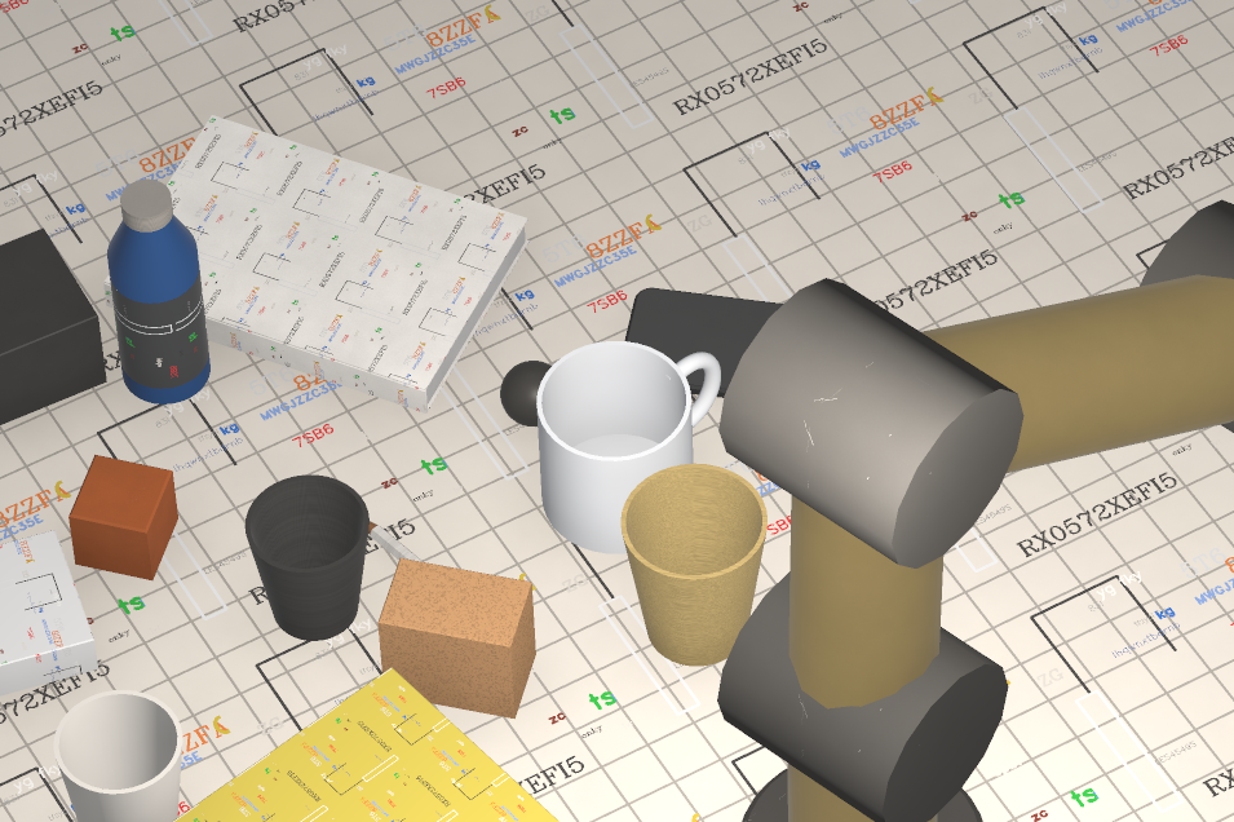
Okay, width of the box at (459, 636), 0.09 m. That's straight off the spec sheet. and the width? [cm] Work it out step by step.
True span ≈ 9.0 cm (given)
So the width is 9.0 cm.
